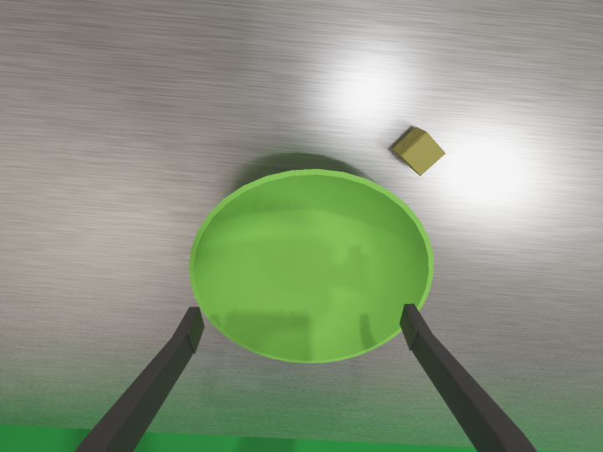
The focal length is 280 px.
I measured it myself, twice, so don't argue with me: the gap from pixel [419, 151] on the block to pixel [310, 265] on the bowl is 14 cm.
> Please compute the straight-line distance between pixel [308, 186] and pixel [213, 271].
11.4 cm.
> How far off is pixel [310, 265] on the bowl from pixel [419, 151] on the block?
14 cm.
